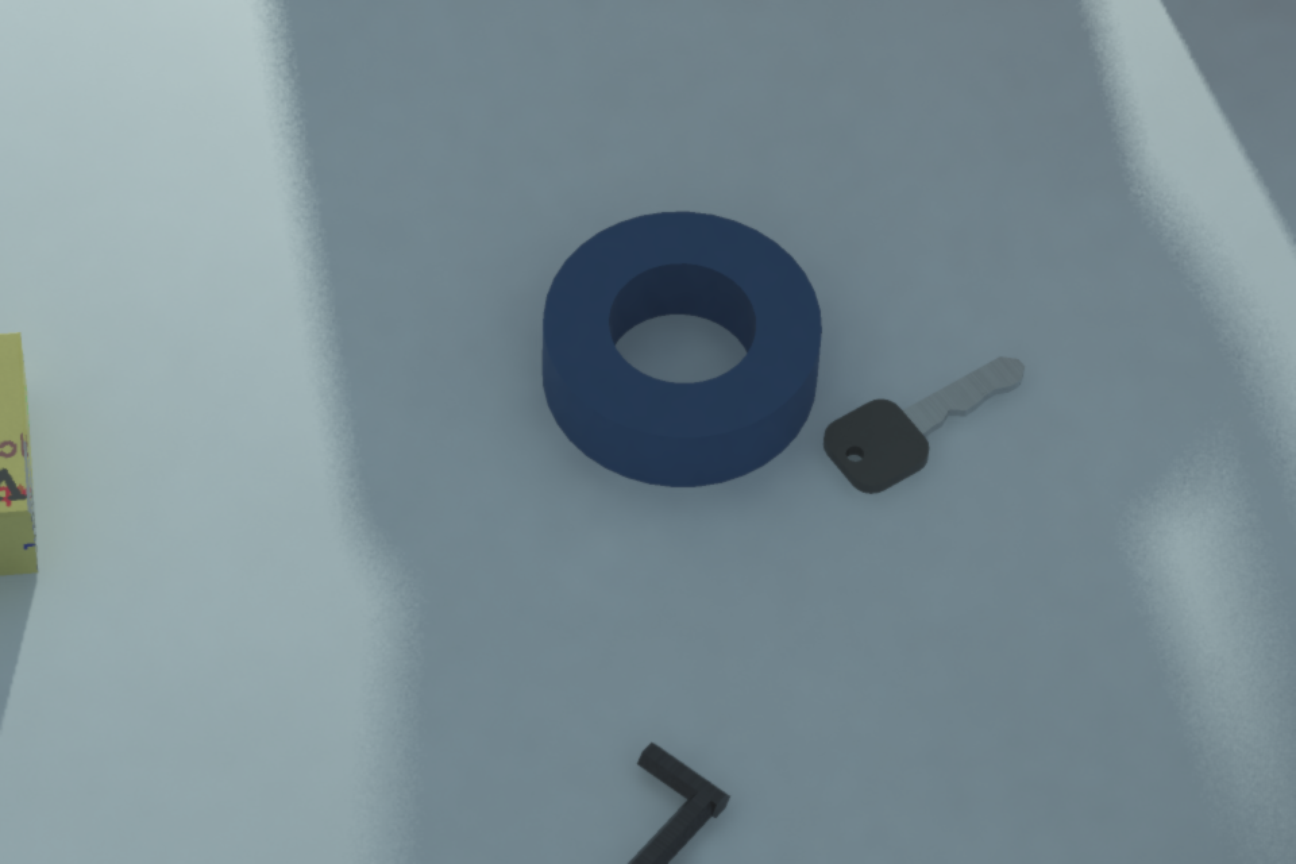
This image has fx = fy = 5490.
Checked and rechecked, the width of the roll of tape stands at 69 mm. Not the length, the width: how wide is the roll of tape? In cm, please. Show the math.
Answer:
Physical size ≈ 6.9 cm (as stated)
No estimate is needed, so the answer is 6.9 cm.
